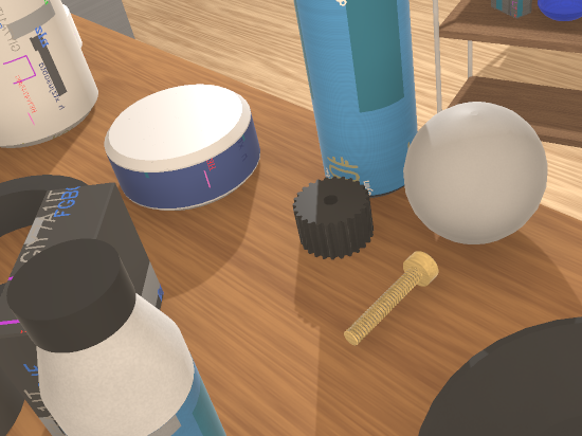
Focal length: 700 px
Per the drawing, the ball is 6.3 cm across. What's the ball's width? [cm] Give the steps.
Physical size = 6.3 cm (your figure)
No estimate is needed, so the answer is 6.3 cm.
